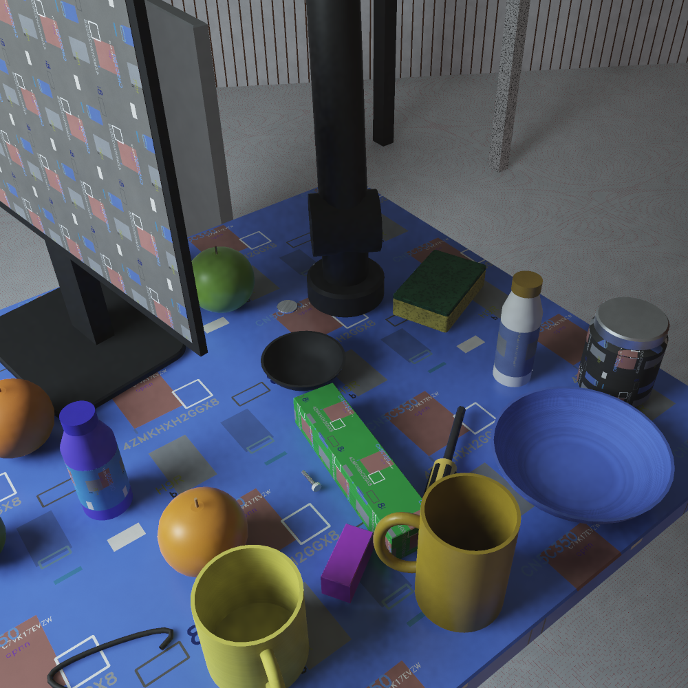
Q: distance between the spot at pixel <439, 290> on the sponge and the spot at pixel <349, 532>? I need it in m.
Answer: 0.362m
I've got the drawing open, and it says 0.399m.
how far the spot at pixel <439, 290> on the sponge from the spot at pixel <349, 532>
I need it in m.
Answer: 0.399m
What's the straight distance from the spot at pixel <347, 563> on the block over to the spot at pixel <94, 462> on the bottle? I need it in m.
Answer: 0.261m
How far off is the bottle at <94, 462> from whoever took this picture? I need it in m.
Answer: 0.739m
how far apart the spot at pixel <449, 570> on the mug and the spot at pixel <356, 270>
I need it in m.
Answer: 0.481m
